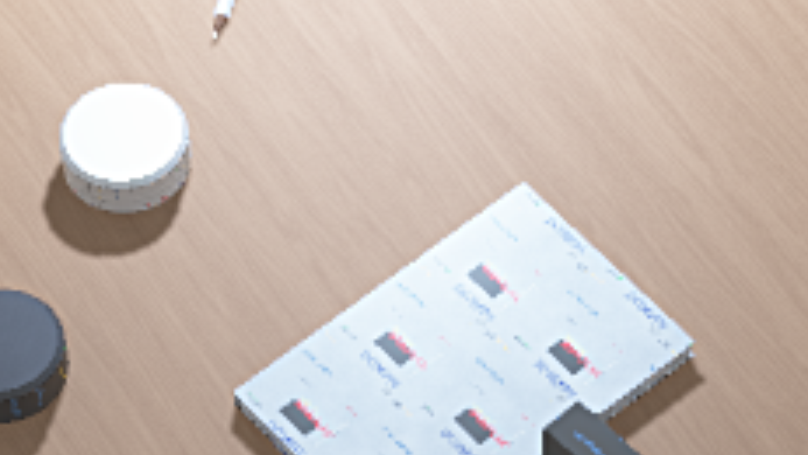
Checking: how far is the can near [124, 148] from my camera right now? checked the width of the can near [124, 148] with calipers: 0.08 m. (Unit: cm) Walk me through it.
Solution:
Physical span ≈ 8.0 cm, as given
Edge pixels: (61, 148), (190, 148)
Span in pixels = 190 − 61 = 129 px
Focal length ≈ 4290 px
Depth = focal length × physical span ÷ span in pixels = 4290 × 8.0 ÷ 129 = 266.0 cm
